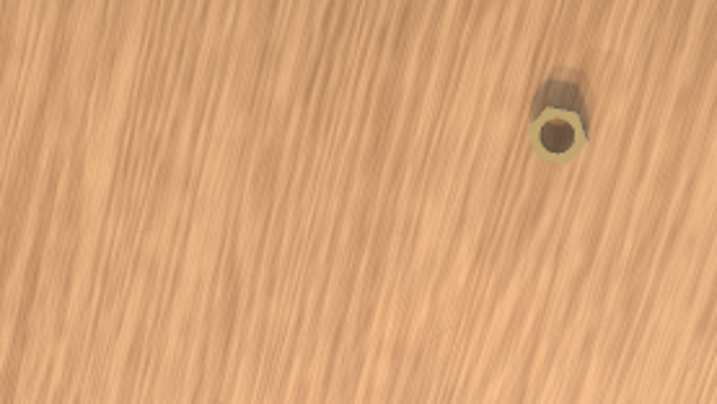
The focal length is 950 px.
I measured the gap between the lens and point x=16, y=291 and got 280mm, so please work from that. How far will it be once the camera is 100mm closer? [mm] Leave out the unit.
180

